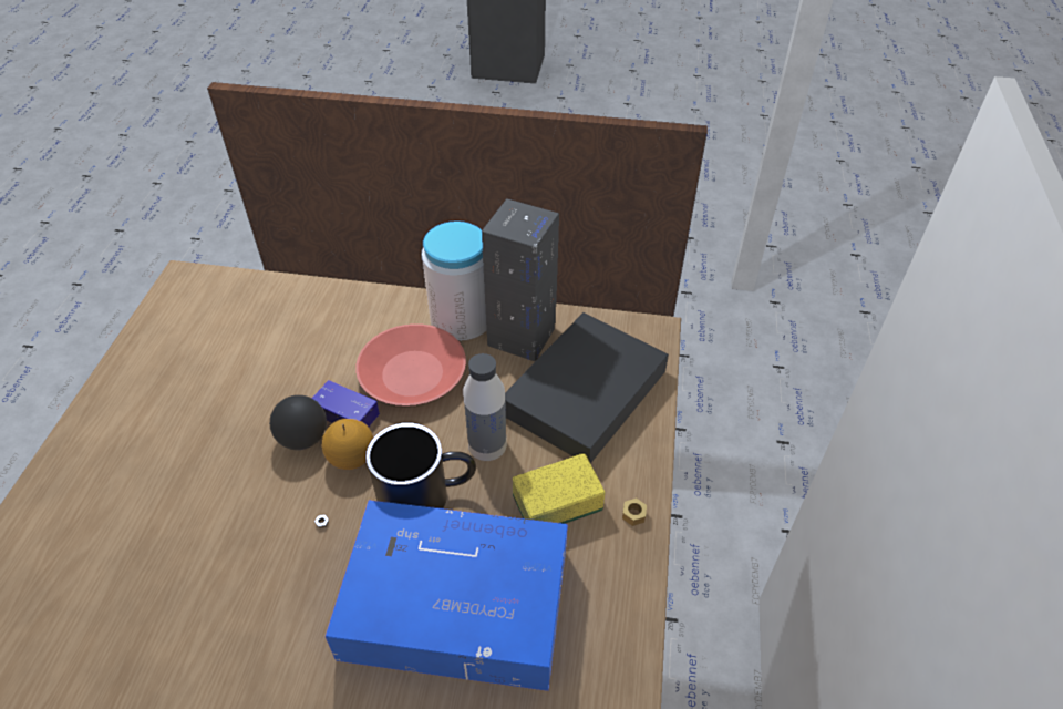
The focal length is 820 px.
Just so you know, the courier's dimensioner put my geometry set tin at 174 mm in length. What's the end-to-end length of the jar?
about 156 mm
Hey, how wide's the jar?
about 75 mm
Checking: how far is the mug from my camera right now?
about 974 mm
